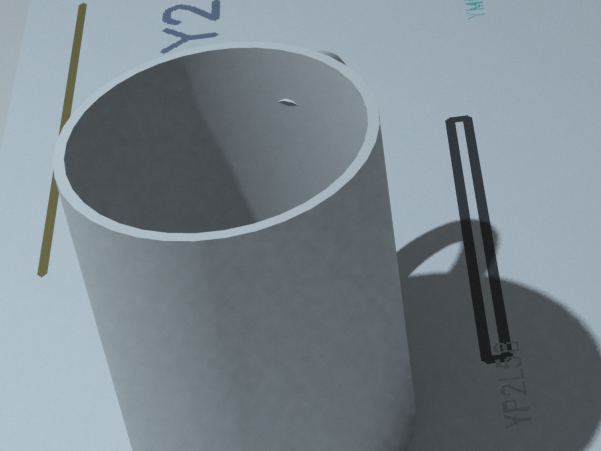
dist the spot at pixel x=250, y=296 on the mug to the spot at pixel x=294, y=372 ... 3.1 cm
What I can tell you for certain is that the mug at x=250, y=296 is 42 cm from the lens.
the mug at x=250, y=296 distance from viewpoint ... 42 cm
